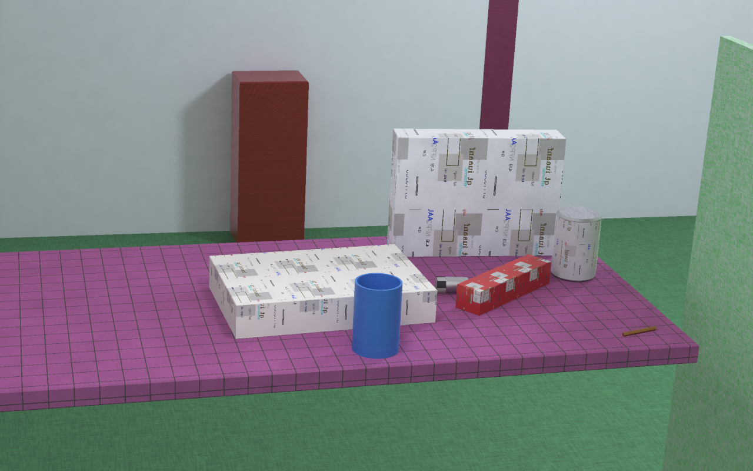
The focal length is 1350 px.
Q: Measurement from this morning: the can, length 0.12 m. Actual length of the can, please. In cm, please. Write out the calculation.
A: Real size = 12.0 cm (your figure)
No estimate is needed, so the answer is 12.0 cm.
